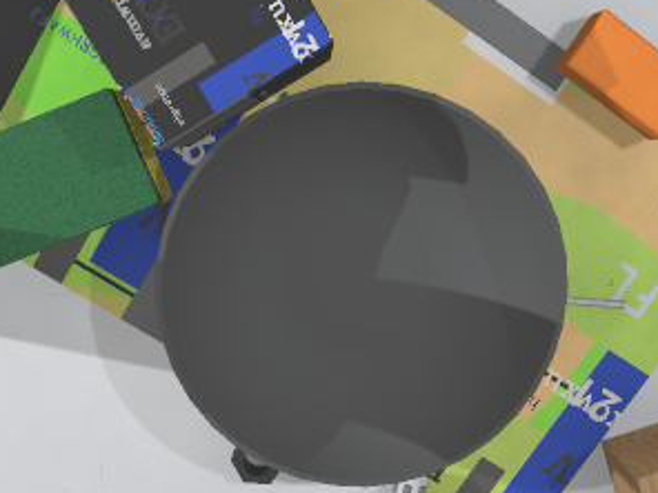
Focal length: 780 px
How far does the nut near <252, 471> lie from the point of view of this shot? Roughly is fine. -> 42 centimeters
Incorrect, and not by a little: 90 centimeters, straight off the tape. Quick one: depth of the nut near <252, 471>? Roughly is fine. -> 90 centimeters
